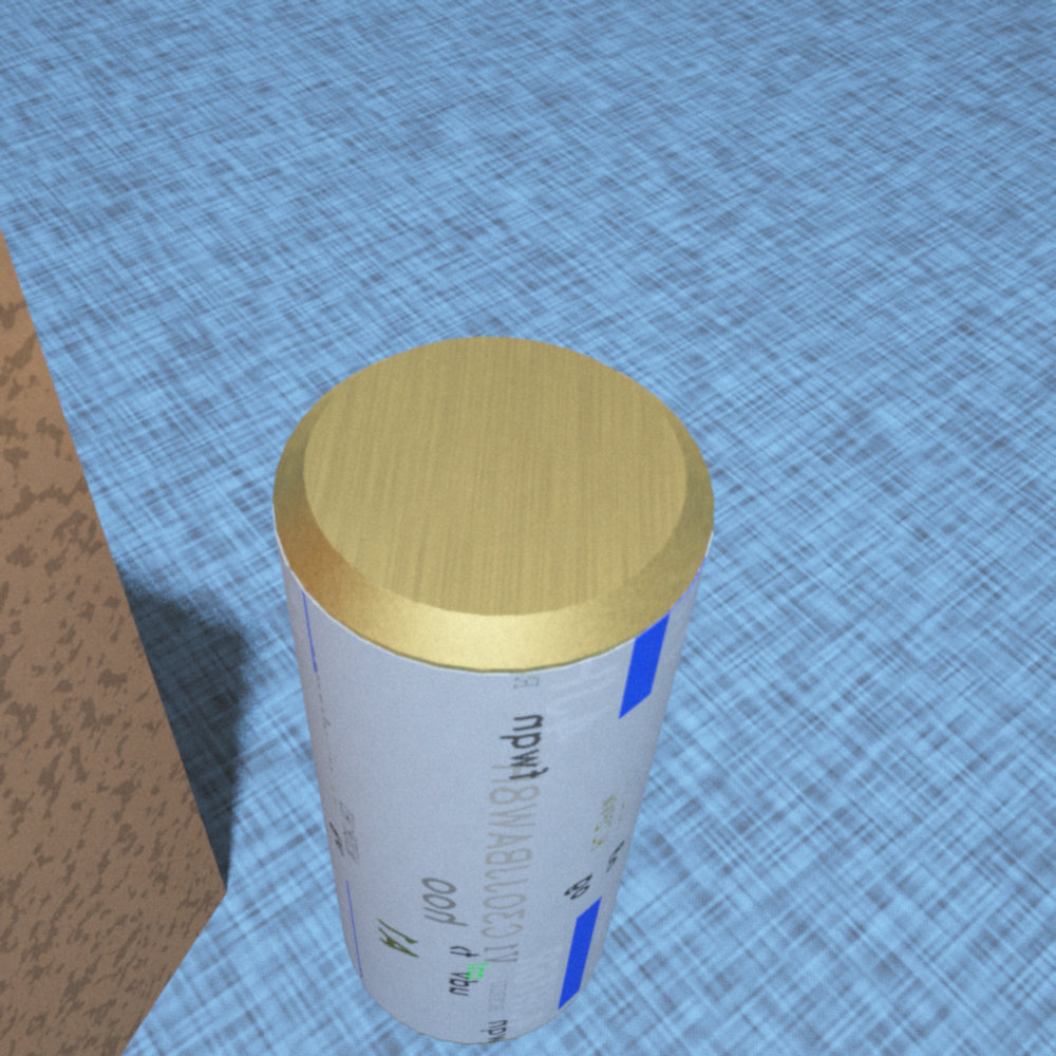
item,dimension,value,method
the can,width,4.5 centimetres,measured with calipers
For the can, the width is 4.5 centimetres.
